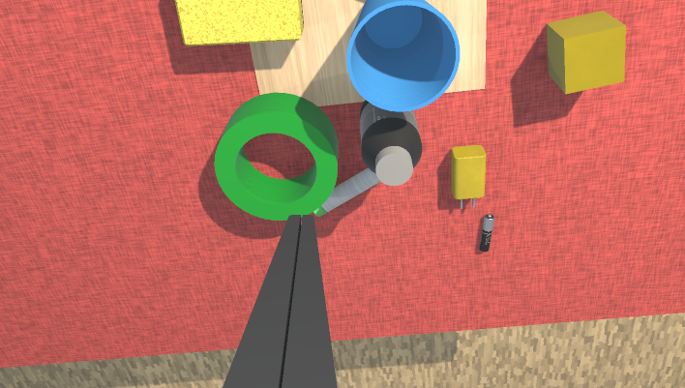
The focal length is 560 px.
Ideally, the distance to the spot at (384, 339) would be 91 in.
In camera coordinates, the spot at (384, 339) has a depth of 61.7 in.
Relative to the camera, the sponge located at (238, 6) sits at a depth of 17.9 in.
